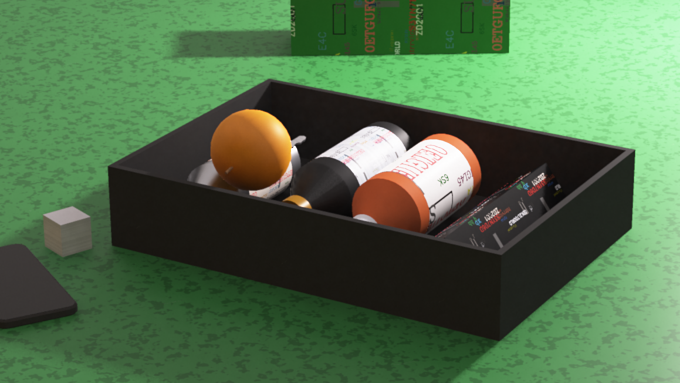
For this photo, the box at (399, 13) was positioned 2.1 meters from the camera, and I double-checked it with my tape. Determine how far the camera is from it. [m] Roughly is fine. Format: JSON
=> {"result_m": 2.1}
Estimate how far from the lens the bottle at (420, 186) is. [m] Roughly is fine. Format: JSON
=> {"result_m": 1.6}
